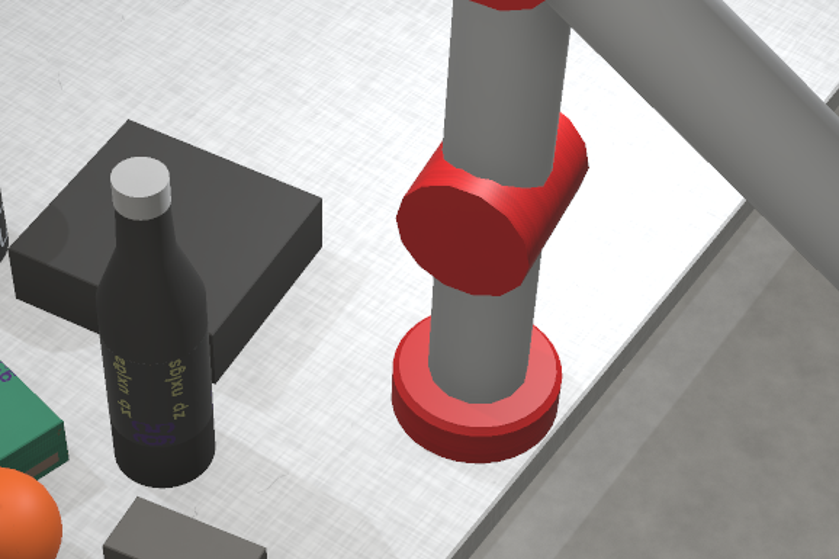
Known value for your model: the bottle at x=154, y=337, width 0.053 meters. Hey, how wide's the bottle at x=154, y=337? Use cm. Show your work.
True span = 5.3 cm (your figure)
Answer: 5.3 cm
